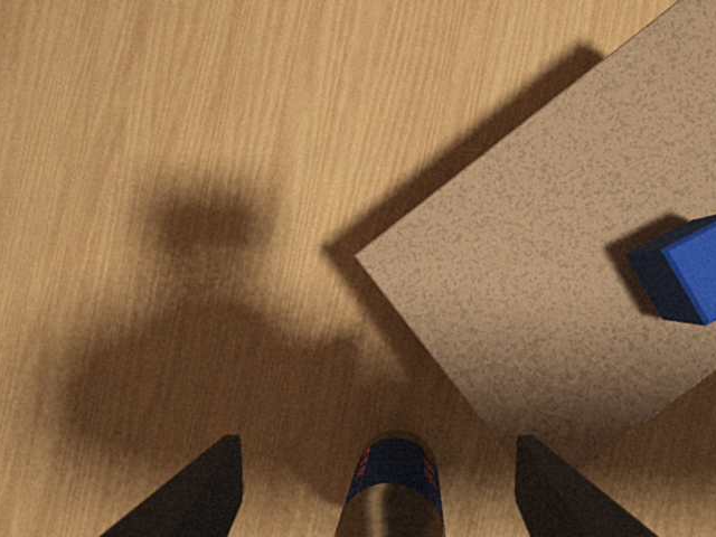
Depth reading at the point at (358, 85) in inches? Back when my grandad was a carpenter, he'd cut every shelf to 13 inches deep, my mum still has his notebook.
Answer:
11.3 inches
